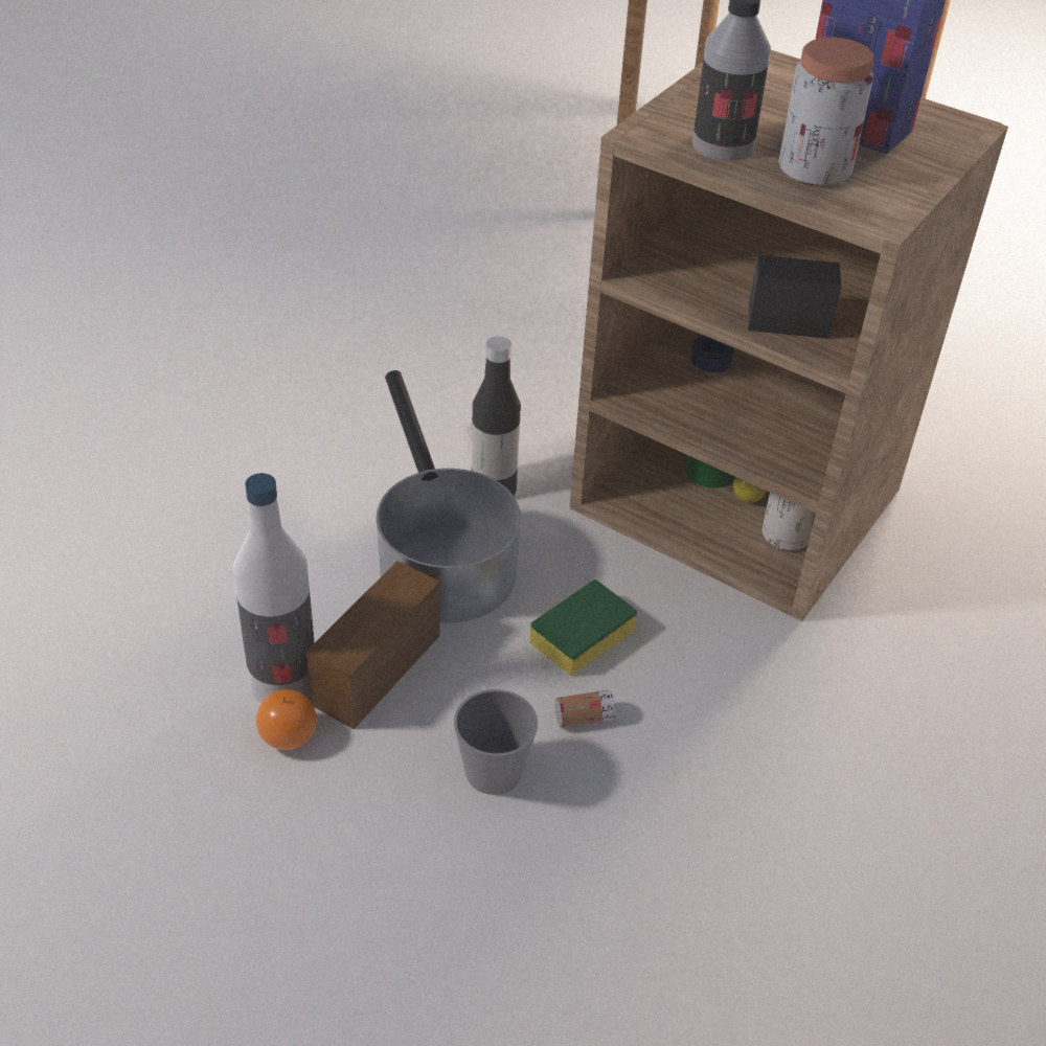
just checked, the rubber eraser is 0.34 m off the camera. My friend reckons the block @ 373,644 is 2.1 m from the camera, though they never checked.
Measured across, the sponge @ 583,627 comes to 0.08 m.
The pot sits 1.79 m from the camera.
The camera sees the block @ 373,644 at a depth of 1.52 m.
